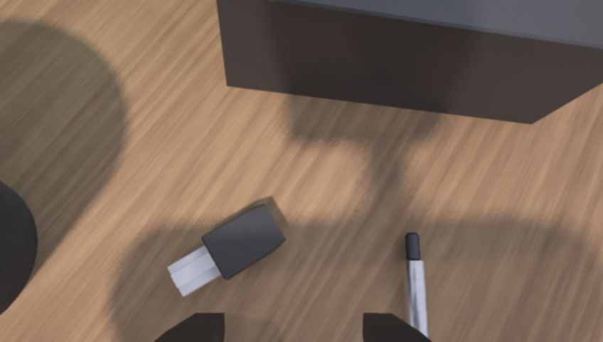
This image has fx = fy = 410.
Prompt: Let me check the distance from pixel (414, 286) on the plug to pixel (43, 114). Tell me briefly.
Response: The segment joining pixel (414, 286) on the plug and pixel (43, 114) has a length of 16 centimeters.

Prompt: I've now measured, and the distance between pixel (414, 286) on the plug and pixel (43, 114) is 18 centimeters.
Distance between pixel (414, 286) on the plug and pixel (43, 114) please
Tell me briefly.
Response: Between pixel (414, 286) on the plug and pixel (43, 114), the distance is 18 centimeters.

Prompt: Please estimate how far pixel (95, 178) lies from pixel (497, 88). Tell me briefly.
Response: The Euclidean distance from pixel (95, 178) to pixel (497, 88) measures 18 centimeters.

